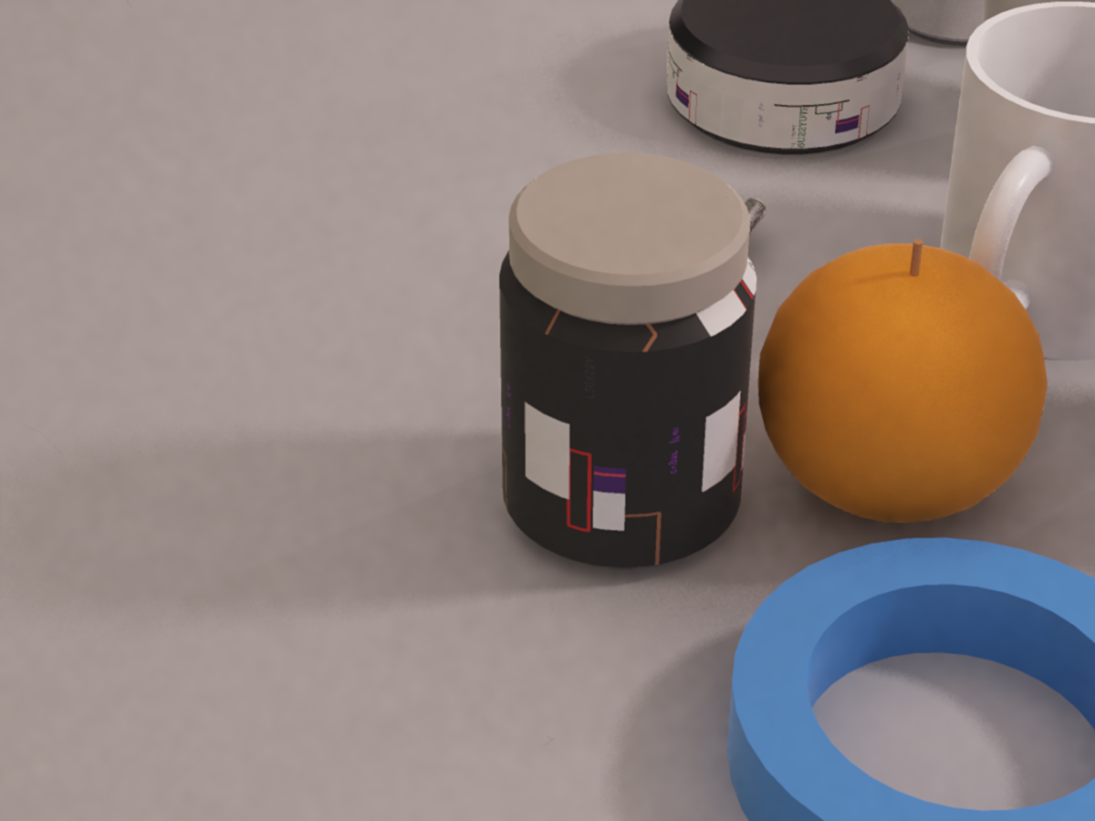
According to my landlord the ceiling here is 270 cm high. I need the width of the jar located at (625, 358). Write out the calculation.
Depth ≈ 57.0 cm
Edges: (500, 360), (750, 360)
Apparent size = 750 − 500 = 250 px
Focal length ≈ 2190 px
True size = depth × apparent size ÷ focal length = 57.0 × 250 ÷ 2190 = 6.5 cm
